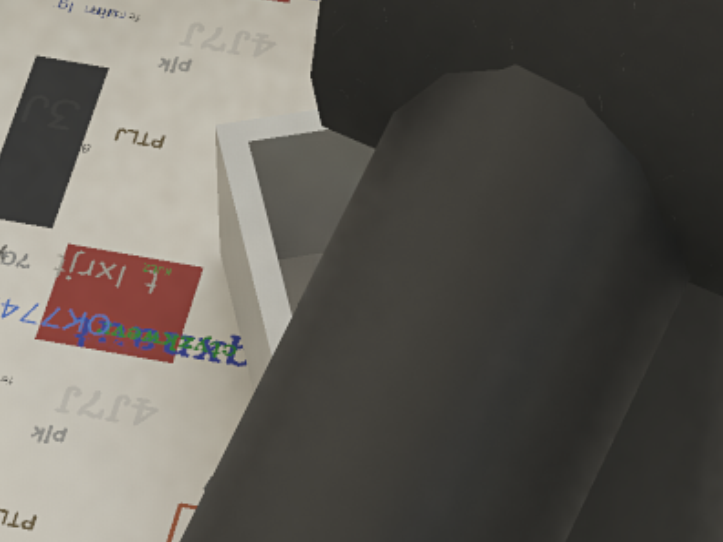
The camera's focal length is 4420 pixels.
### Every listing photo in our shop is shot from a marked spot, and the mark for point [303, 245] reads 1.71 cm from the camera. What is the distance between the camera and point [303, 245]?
I think there's been a mix-up: it looks like 1.71 meters, not 1.71 cm.

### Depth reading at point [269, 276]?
1.62 meters

